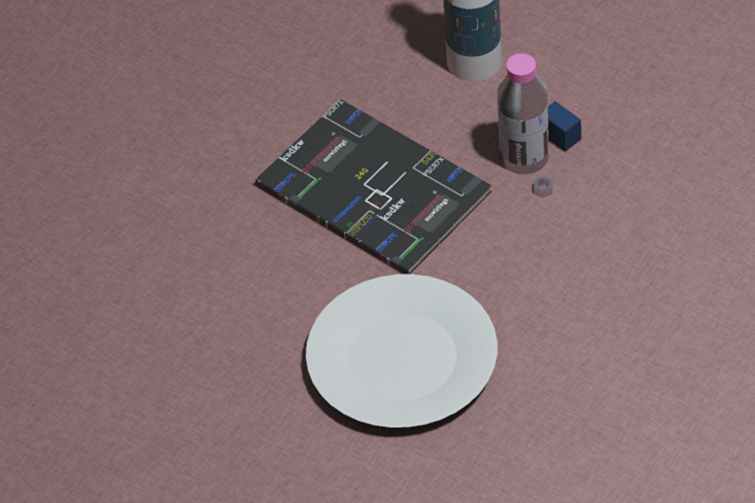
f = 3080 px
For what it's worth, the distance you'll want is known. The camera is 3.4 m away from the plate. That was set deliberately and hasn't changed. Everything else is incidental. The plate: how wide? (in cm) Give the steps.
Depth ~ 340.0 cm (your figure)
Opposite edges: (307, 350), (496, 350)
Size in the image = 496 - 307 = 189 px
Real size = depth * size in the image / focal length = 340.0 * 189 / 3080 = 20.9 cm
